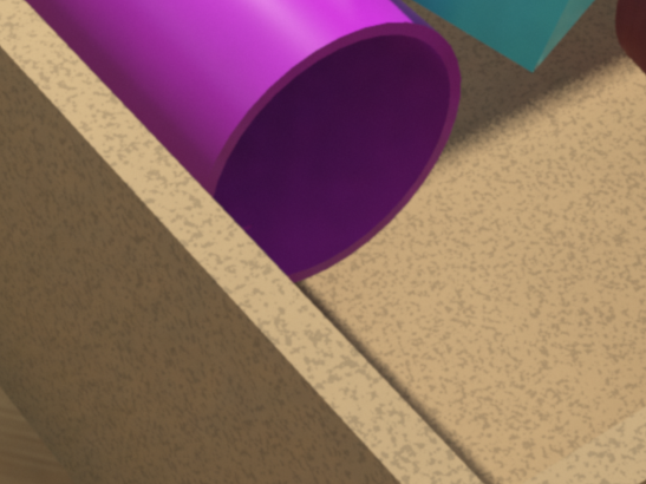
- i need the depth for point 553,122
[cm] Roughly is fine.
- about 51 cm
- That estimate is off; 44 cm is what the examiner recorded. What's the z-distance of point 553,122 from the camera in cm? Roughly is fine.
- 44 cm
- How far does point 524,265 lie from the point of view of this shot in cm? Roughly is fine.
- about 41 cm
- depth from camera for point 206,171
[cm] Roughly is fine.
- about 33 cm
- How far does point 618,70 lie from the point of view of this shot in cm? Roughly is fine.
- about 45 cm
